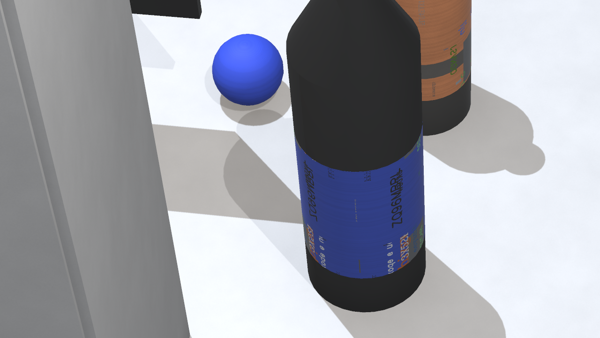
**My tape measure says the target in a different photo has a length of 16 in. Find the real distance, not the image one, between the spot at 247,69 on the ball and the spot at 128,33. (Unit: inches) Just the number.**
14.5

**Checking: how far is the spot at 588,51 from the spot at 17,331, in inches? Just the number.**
28.1

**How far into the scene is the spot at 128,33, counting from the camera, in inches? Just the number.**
44.1

